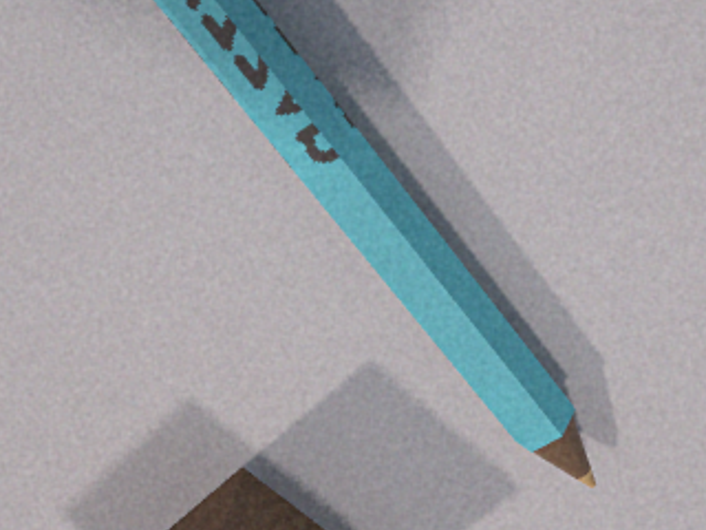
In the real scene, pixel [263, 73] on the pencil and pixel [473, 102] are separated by 2.7cm, point to point.
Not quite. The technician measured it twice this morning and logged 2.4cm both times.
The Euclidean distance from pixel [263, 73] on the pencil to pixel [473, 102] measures 2.4cm.
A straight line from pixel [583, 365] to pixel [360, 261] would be 3.1cm long.
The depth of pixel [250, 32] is 11.6cm.
